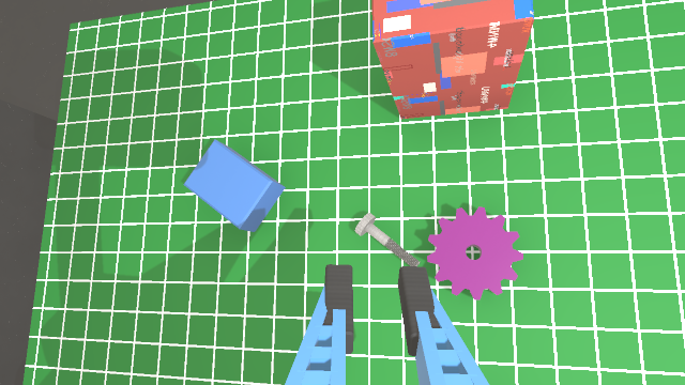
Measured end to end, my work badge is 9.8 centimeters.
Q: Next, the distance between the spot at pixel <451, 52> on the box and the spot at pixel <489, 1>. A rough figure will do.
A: approx. 3 centimeters
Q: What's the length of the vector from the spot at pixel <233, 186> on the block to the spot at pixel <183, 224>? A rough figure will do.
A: approx. 6 centimeters
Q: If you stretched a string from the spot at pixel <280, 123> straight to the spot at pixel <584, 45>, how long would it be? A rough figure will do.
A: approx. 19 centimeters
